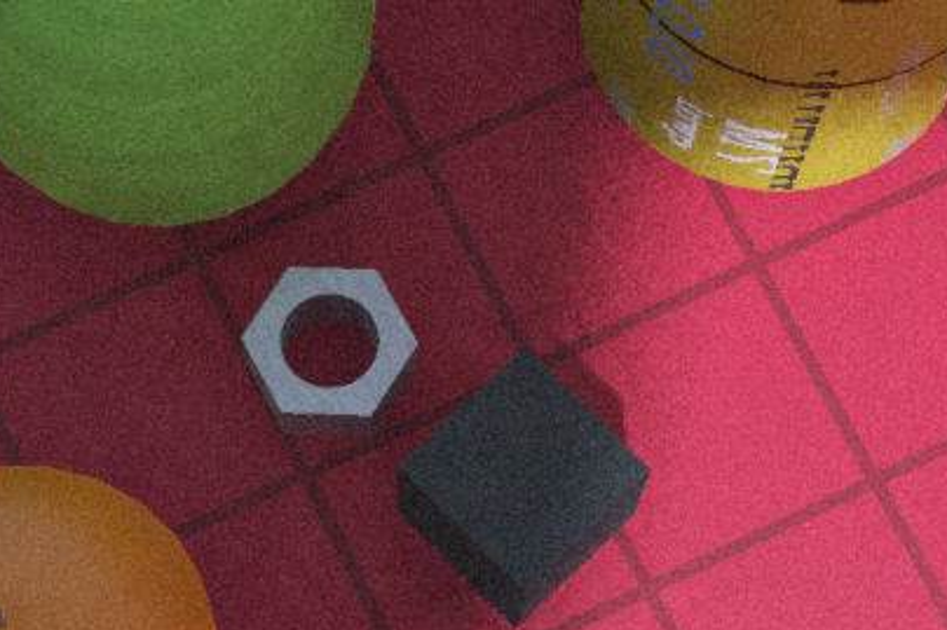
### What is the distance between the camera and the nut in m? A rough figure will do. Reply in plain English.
I'd estimate 0.46 meters.

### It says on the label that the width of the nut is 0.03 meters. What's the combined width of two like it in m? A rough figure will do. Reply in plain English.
Going by the figure you gave, it's 0.06 meters.

